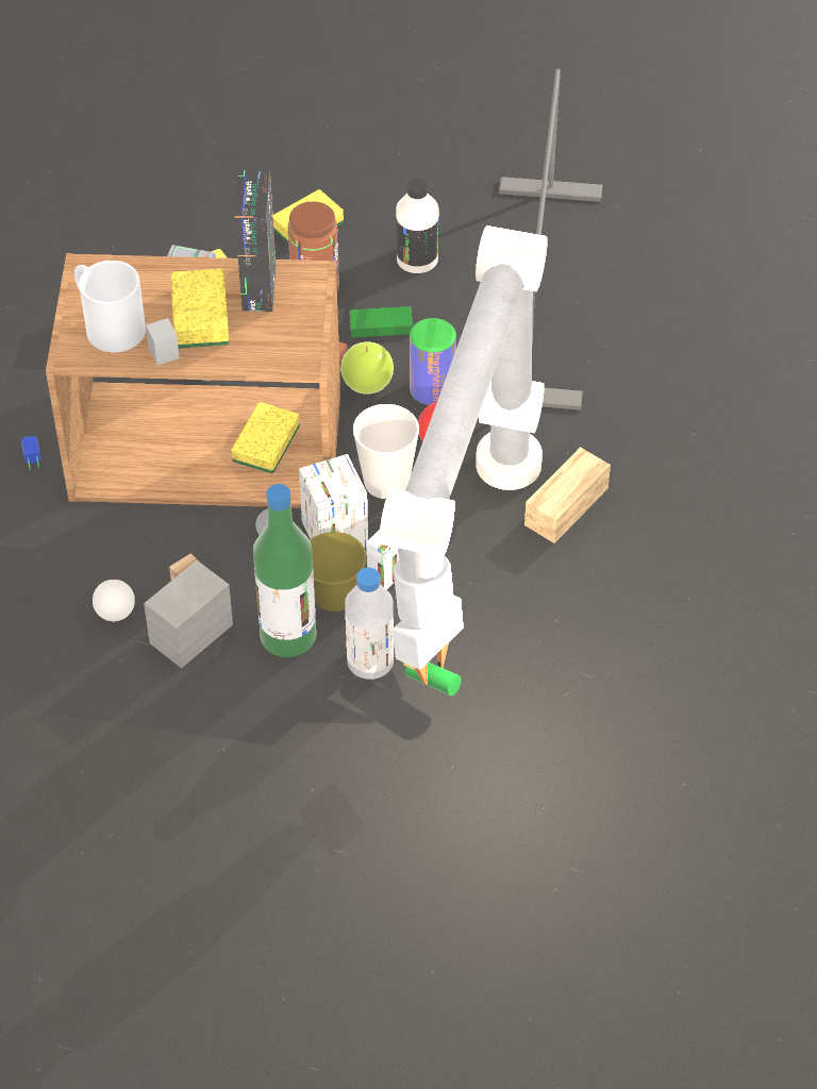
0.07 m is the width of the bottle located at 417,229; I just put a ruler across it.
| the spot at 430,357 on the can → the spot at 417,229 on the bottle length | 0.31 m. |
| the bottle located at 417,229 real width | 0.07 m. |
